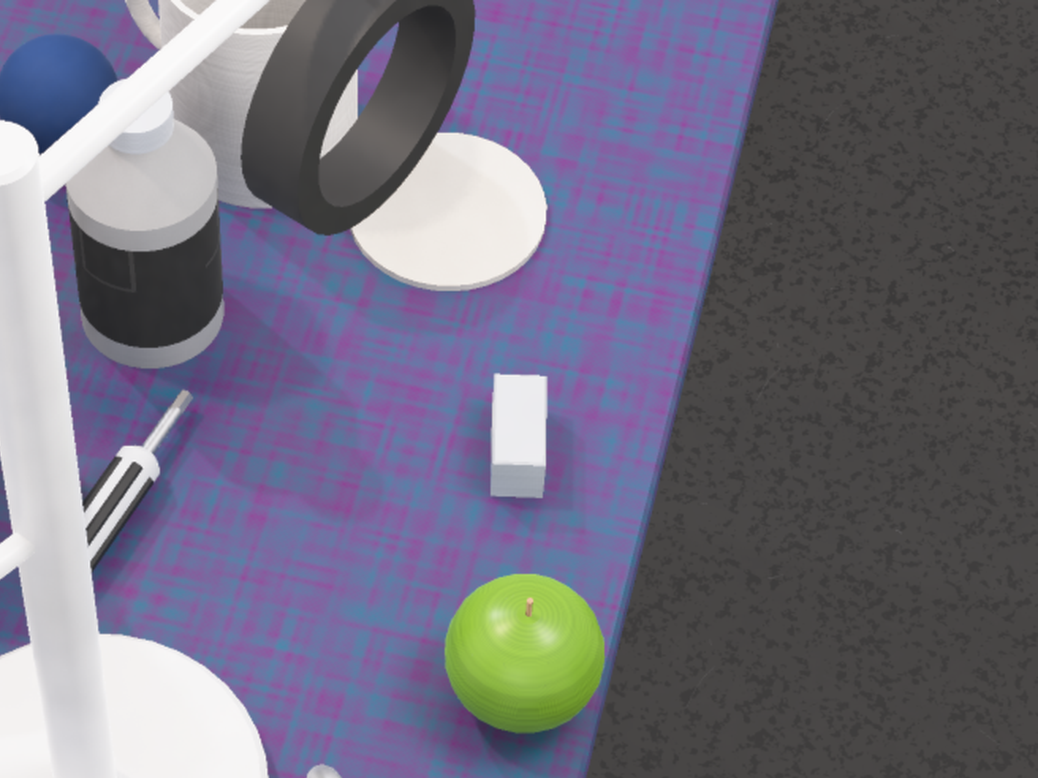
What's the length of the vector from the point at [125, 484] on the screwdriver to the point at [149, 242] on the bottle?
About 10.2 centimetres
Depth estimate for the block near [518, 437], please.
About 124.1 centimetres
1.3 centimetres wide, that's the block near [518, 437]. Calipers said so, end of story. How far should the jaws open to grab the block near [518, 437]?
1.3 centimetres
